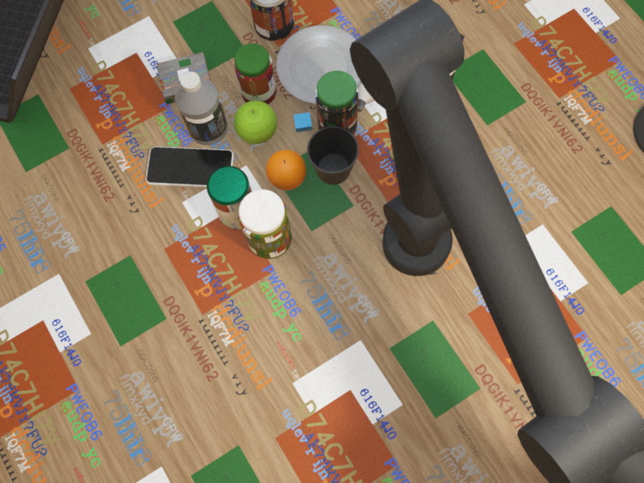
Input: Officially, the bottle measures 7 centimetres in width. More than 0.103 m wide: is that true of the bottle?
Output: no
